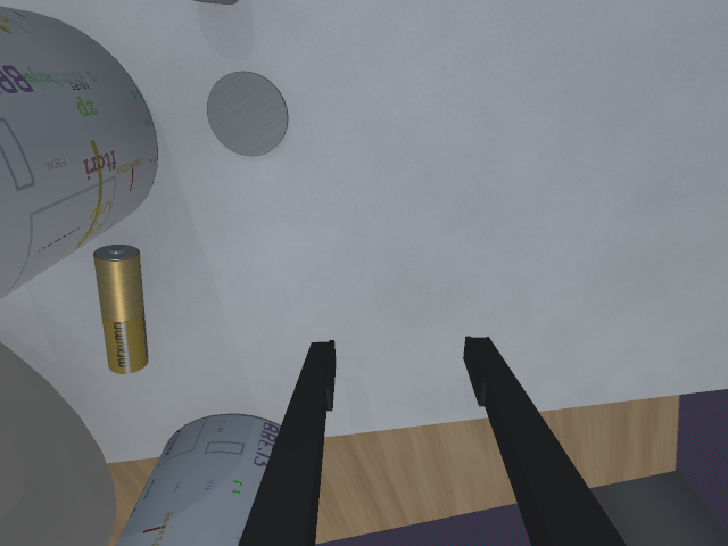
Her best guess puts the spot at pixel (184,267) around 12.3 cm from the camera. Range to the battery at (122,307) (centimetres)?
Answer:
15
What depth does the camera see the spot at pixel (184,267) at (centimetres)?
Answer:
15.9
